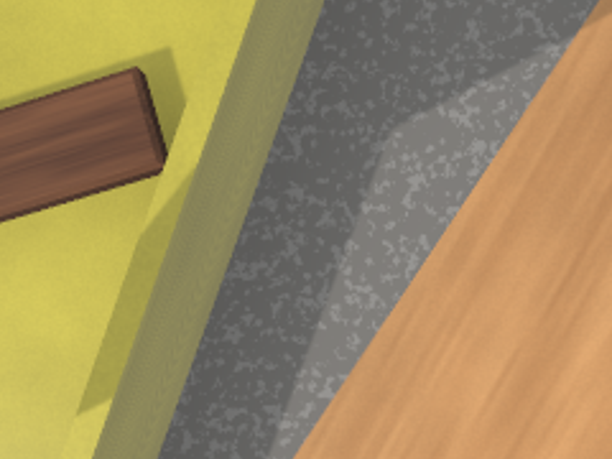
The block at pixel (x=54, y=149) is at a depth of 22.2 cm.
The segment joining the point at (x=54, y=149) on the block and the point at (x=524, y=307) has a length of 11.6 cm.
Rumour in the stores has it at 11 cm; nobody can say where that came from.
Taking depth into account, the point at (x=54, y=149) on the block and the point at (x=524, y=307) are 11.6 cm apart.
